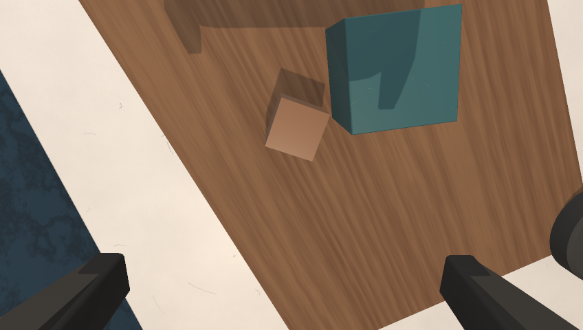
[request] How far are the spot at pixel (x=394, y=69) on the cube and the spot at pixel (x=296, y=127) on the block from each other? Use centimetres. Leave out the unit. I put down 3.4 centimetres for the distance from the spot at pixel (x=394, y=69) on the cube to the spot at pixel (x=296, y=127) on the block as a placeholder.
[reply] 6.7
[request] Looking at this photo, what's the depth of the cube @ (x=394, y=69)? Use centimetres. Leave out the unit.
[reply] 16.7
